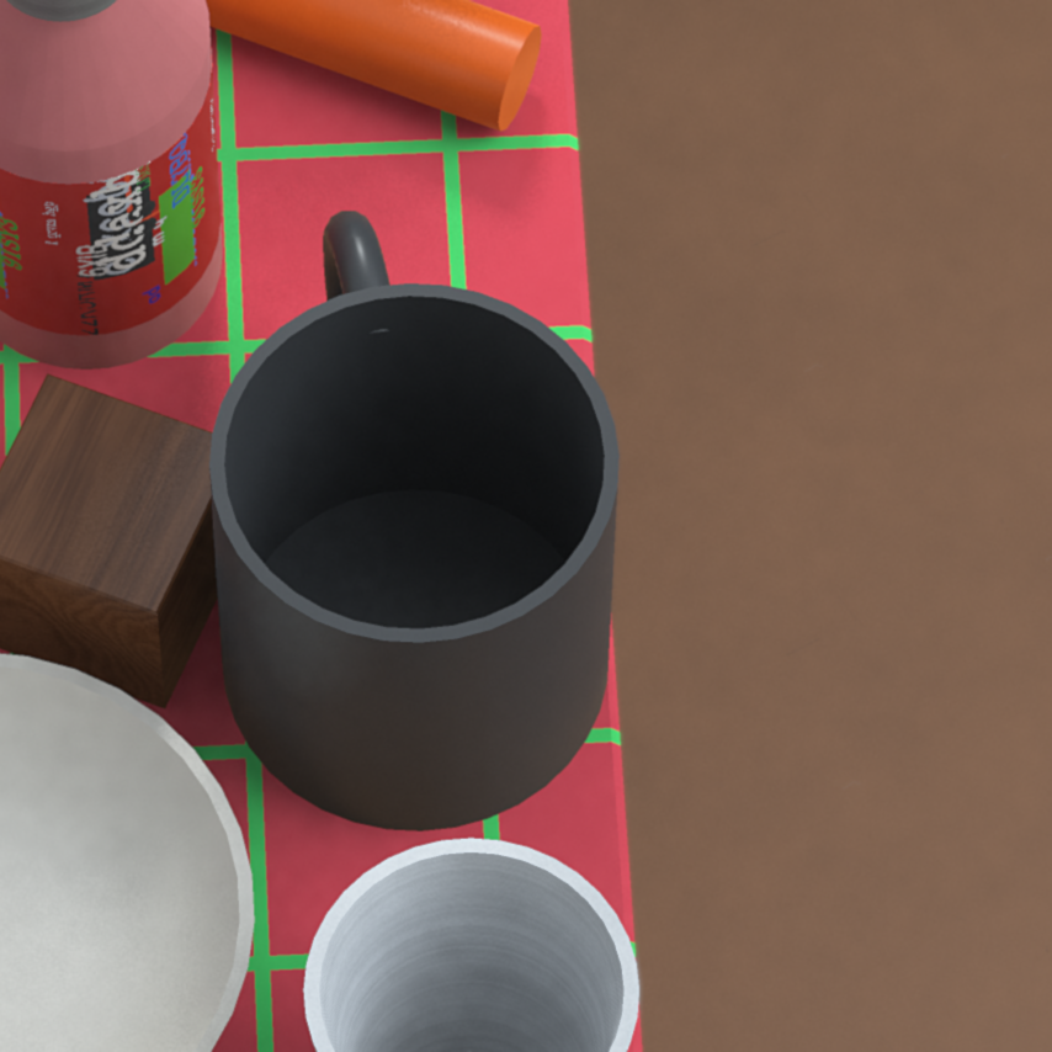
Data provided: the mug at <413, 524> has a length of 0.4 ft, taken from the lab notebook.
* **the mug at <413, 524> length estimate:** 0.4 ft
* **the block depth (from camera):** 4.6 ft
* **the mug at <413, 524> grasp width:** 0.3 ft
